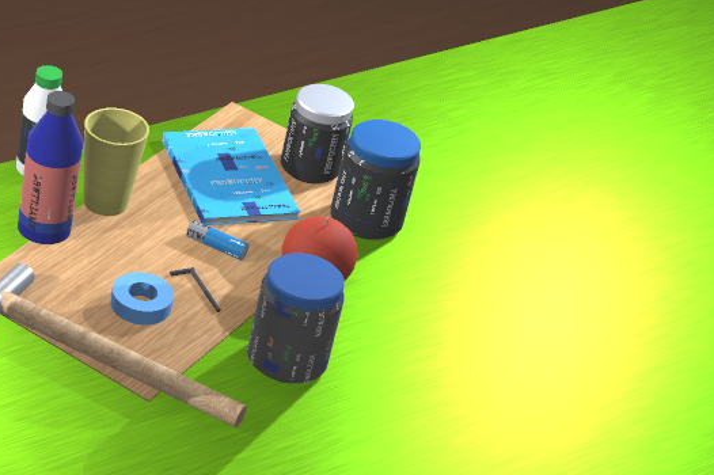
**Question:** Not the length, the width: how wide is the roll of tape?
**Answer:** 0.07 m.

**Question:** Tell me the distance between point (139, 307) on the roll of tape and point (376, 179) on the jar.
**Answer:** 0.33 m.

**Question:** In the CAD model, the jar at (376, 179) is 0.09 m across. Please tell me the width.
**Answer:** 0.09 m.

